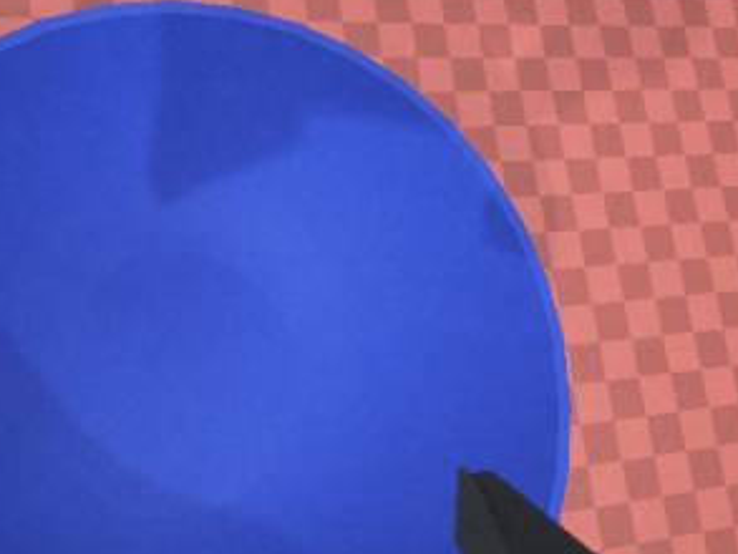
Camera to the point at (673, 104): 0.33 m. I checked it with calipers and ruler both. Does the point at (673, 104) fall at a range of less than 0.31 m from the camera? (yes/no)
No.
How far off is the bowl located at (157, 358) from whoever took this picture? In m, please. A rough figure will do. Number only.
0.23
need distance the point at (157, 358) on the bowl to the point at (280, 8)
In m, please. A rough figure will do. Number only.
0.14
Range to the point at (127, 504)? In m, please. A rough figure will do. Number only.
0.22
